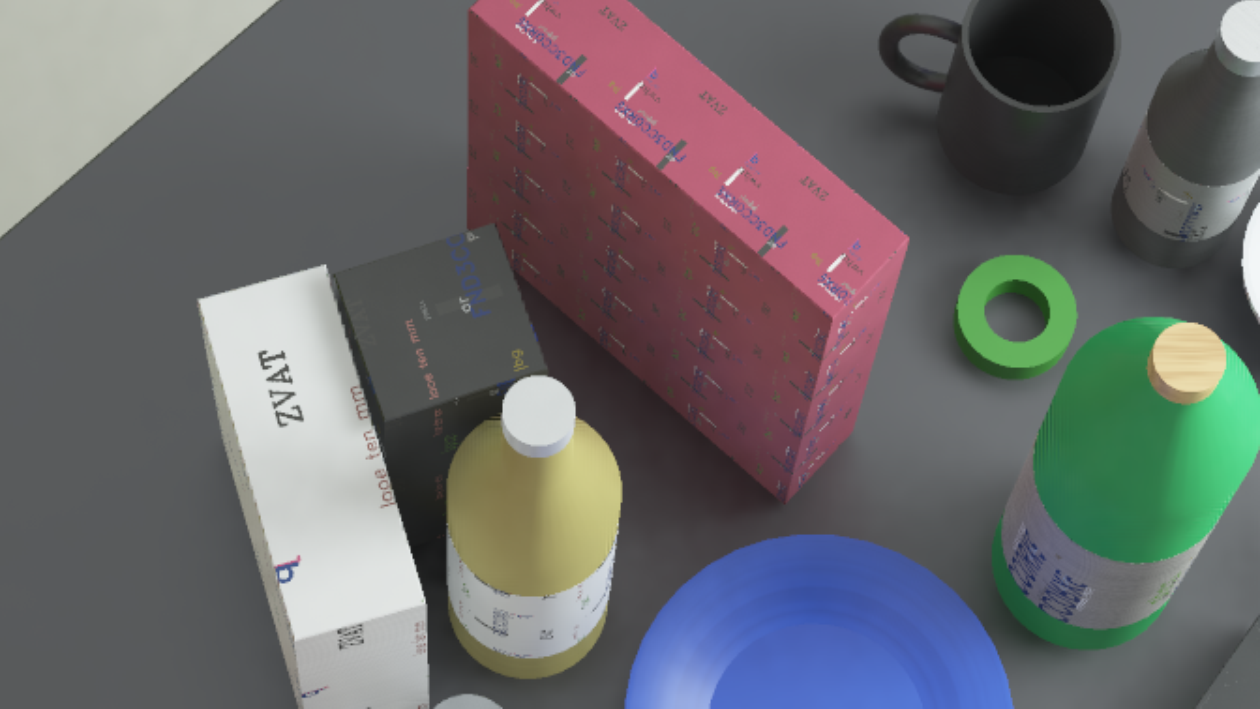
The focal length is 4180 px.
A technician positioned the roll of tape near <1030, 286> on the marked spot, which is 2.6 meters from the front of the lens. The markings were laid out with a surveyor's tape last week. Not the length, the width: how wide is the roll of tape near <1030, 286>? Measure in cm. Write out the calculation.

Distance ≈ 260.0 cm (from the question)
Endpoints: (959, 299), (1071, 336)
Apparent size = sqrt((1071 - 959)^2 + (336 - 299)^2) = 118 px
Actual size = distance * apparent size / focal length = 260.0 * 118 / 4180 = 7.3 cm
